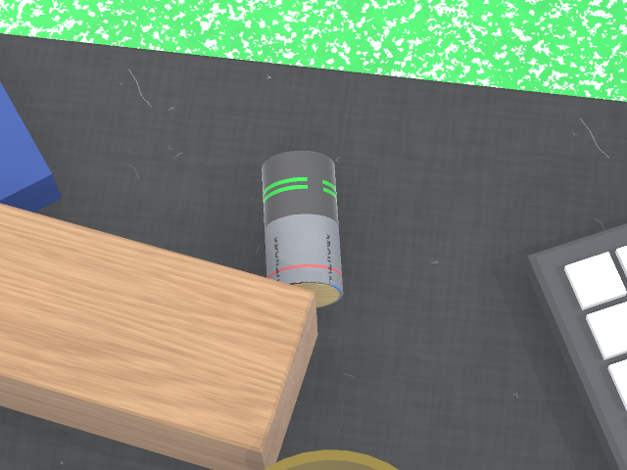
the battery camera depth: 51.7 centimeters
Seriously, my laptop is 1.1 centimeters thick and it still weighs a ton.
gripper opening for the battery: 2.5 centimeters
